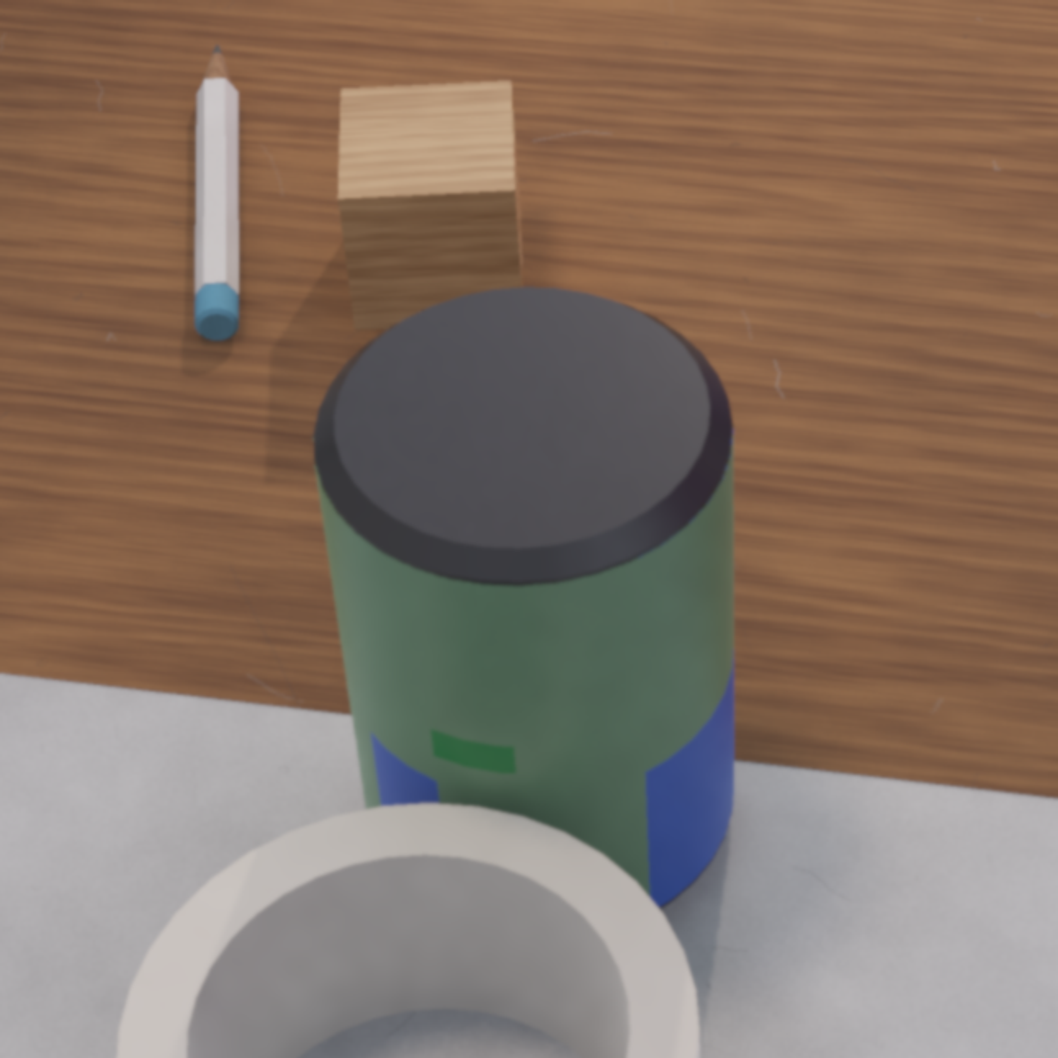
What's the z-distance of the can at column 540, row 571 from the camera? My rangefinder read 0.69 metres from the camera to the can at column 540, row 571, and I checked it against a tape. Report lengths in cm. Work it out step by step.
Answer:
Distance ~ 69.0 cm (your figure)
There's nothing to calculate: the depth is 69.0 cm.
